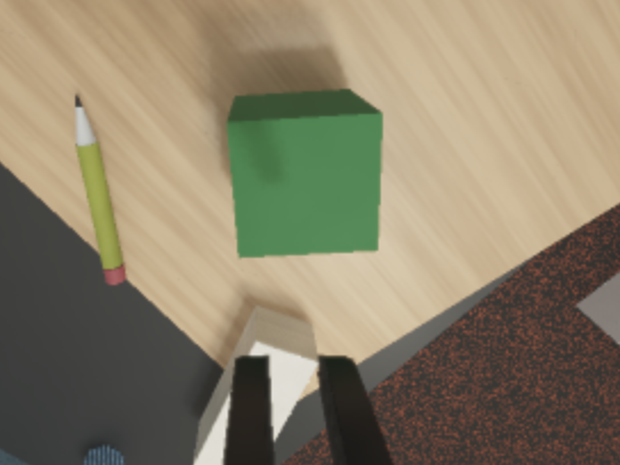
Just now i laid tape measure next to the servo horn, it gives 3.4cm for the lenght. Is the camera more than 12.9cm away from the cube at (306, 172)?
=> Yes.
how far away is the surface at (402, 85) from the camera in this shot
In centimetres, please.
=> 20.4cm.
